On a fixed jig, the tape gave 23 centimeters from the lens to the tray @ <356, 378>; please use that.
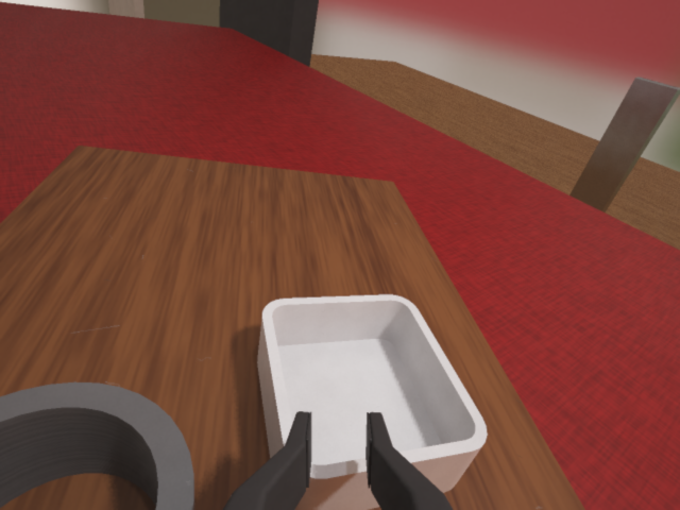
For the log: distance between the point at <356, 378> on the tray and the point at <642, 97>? Straight line: 122.9 centimeters.
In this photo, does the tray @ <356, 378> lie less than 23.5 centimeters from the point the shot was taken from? Yes
